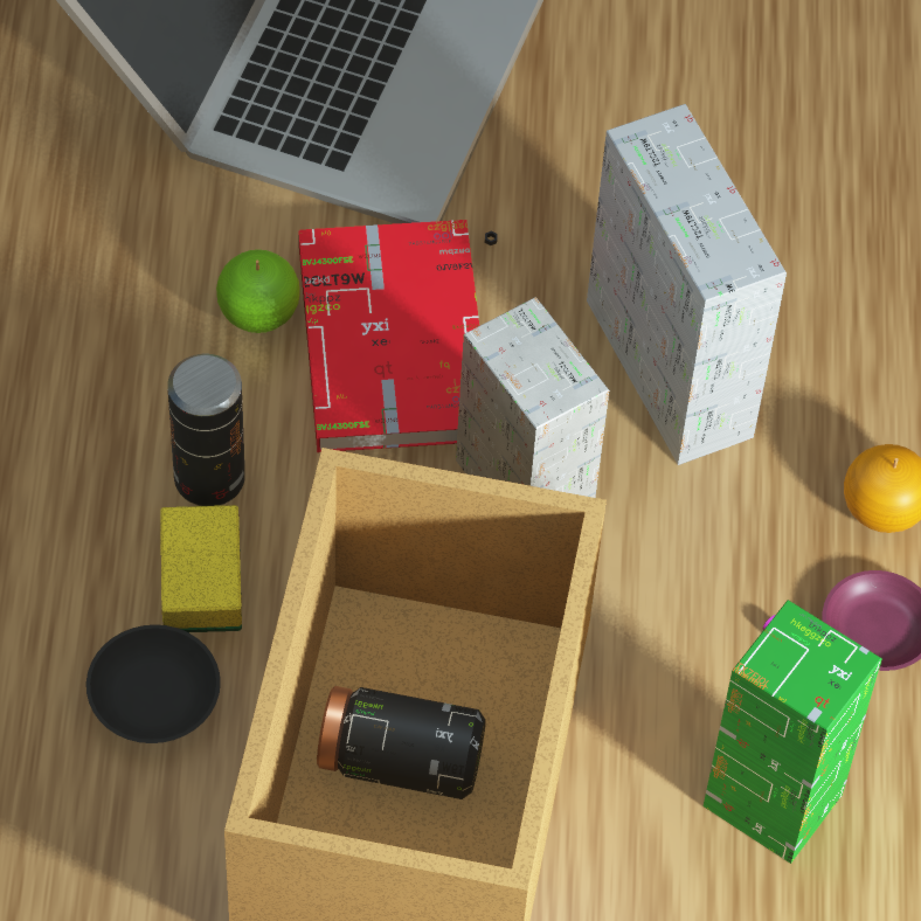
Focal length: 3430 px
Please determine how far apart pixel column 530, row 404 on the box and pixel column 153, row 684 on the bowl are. Approx. 34 cm.
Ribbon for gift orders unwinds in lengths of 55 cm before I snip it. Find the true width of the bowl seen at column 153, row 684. Approx. 10 cm.
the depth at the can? Approx. 246 cm.
